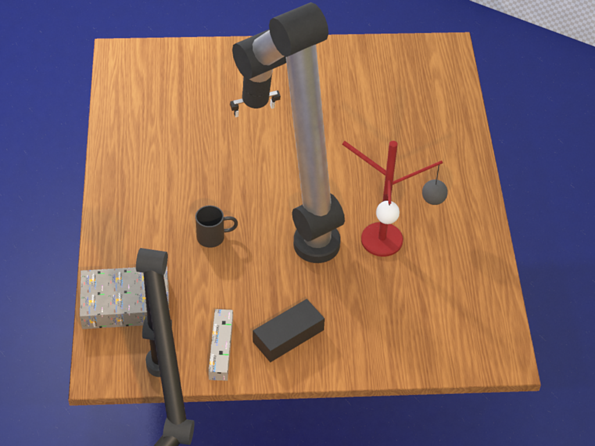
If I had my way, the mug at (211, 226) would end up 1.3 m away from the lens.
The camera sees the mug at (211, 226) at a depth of 3.3 m.
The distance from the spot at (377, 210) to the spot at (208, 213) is 0.5 m.
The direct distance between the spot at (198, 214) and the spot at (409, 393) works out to 0.7 m.
